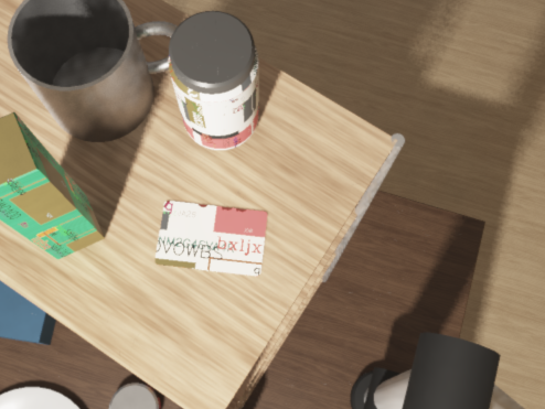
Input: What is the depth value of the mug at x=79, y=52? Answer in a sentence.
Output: The mug at x=79, y=52 sits 23.5 inches from the camera.
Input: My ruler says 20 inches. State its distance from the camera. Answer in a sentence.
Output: The range from the camera to the mug at x=79, y=52 is 20 inches.
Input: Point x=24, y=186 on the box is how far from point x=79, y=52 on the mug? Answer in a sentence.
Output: The Euclidean distance from point x=79, y=52 on the mug to point x=24, y=186 on the box measures 7.8 inches.
